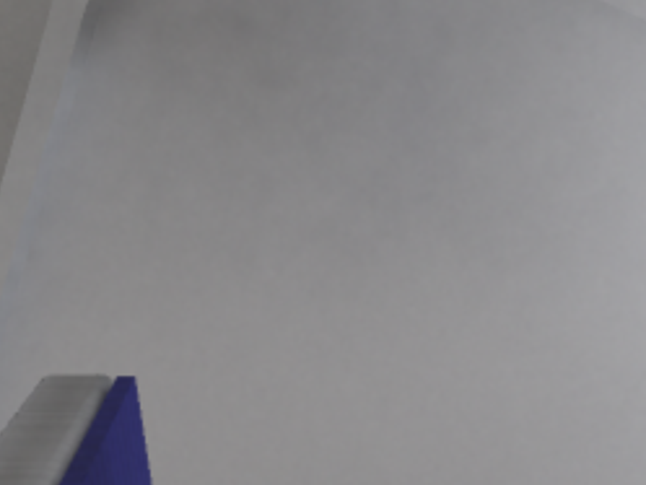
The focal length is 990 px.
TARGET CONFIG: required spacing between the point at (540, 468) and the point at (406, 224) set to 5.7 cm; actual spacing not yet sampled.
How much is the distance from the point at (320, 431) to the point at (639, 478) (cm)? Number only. 6
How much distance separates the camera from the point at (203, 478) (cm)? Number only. 18.6
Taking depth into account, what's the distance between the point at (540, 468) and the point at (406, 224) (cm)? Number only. 5.5
